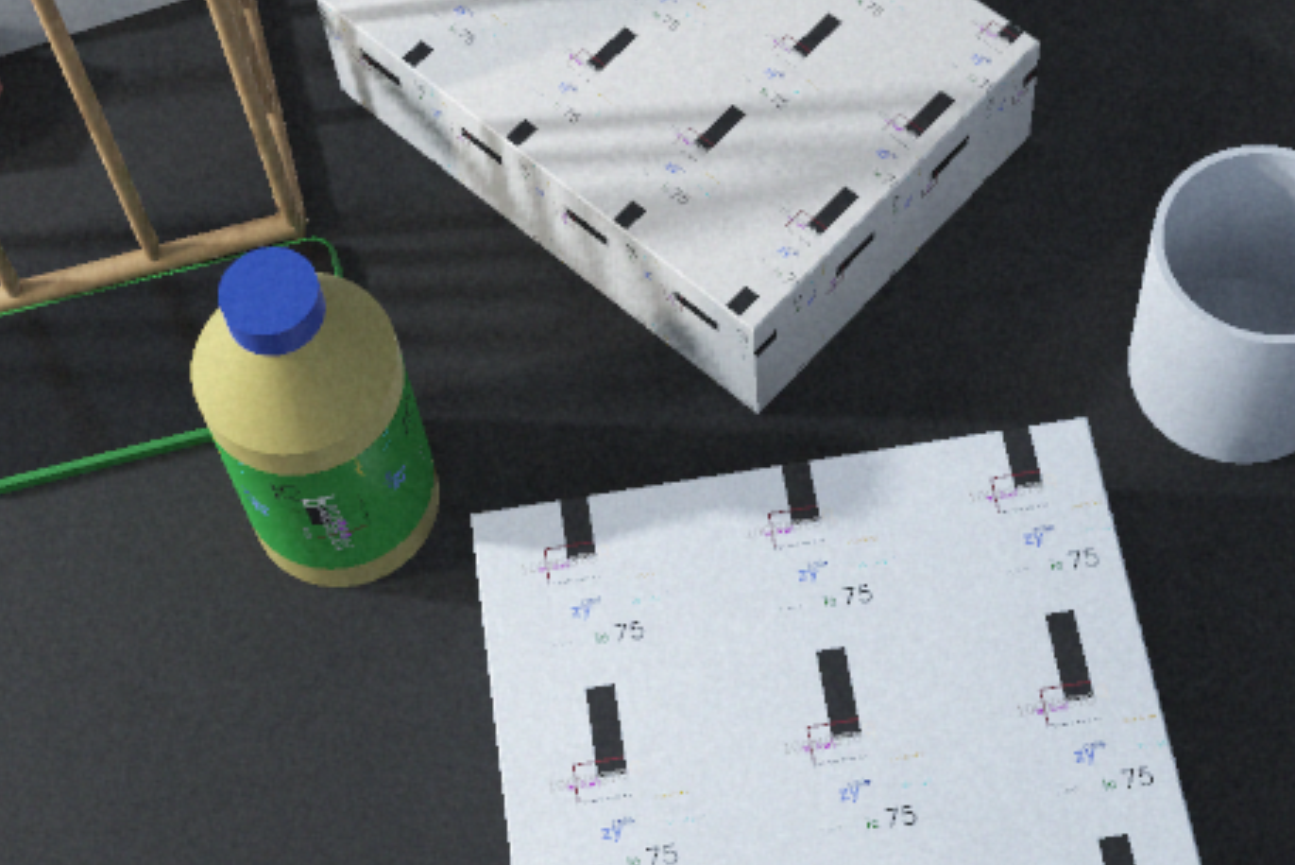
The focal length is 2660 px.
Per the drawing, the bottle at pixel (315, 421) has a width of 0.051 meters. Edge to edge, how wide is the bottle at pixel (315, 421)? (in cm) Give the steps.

True span = 5.1 cm (as stated)
Answer: 5.1 cm
